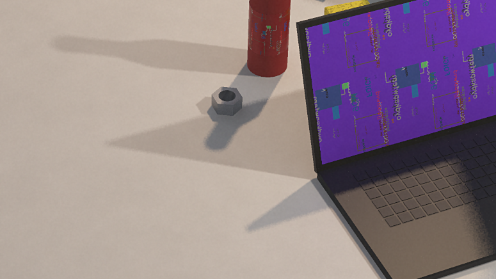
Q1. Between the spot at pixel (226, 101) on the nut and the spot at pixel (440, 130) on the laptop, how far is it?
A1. approximately 0.31 meters

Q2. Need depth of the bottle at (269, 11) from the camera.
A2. approximately 2.35 meters

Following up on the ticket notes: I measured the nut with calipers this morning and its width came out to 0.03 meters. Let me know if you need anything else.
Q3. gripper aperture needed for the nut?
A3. 0.03 meters

